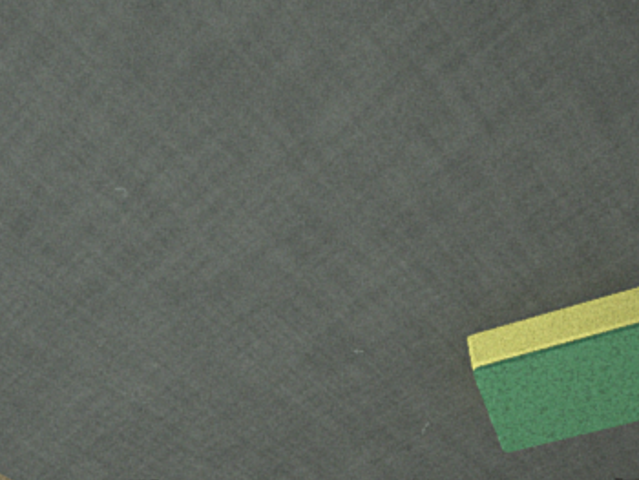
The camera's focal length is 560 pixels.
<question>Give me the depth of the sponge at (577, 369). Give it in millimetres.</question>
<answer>Depth: 287 mm.</answer>
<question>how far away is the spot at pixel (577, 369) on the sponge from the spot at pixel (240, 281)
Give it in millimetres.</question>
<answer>Around 193 mm, point to point.</answer>
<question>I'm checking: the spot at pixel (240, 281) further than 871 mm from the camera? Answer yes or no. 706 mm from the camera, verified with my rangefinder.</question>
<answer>no</answer>
